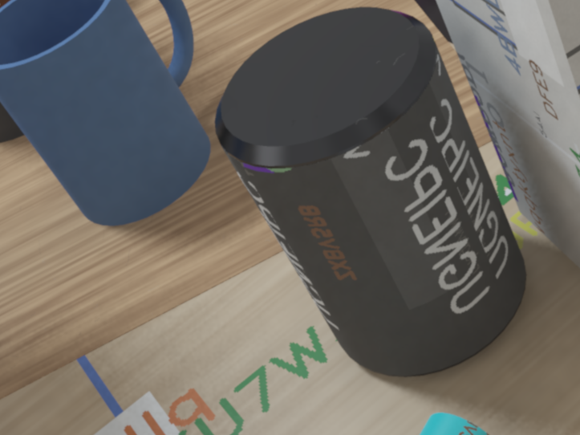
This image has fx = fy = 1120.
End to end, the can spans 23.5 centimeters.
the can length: 23.5 centimeters
